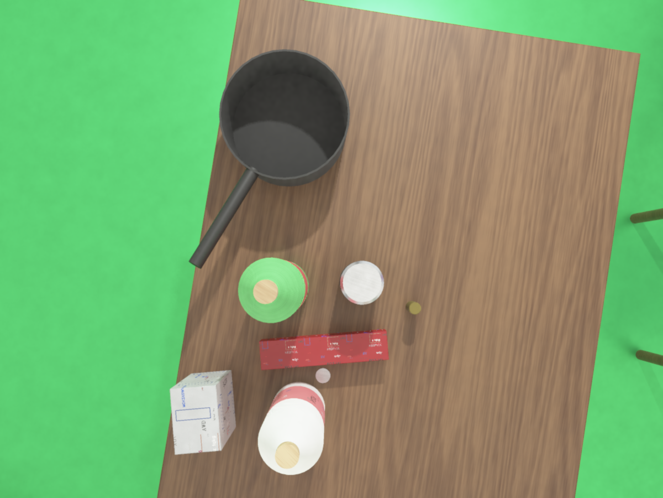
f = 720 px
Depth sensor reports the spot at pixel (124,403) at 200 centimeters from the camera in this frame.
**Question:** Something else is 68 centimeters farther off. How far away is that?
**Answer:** 268 centimeters.

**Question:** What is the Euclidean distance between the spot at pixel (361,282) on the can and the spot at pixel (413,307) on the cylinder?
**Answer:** 11.8 centimeters.

